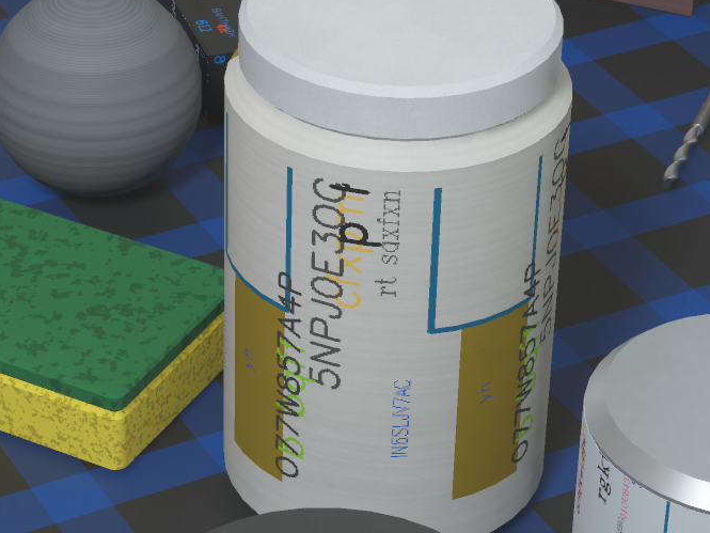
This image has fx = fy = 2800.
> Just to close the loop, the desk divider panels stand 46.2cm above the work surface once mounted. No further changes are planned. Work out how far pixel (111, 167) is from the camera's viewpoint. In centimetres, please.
84.4cm
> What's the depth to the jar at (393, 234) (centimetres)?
66.9cm
